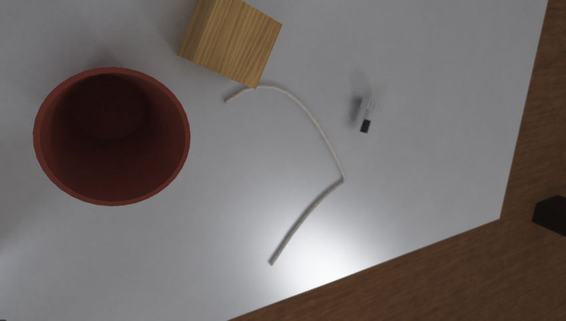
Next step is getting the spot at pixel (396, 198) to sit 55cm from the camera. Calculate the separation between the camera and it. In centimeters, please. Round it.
Roughly 48cm.

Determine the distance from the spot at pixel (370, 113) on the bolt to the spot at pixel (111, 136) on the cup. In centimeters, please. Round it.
Roughly 25cm.

